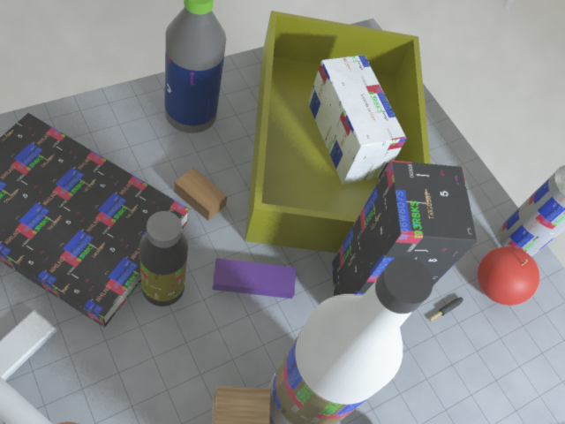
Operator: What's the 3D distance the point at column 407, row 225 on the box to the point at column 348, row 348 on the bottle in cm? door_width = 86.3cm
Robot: Roughly 12.5 centimetres in a straight line.
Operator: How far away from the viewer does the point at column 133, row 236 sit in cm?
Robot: It's roughly 63.6 centimetres from the lens.
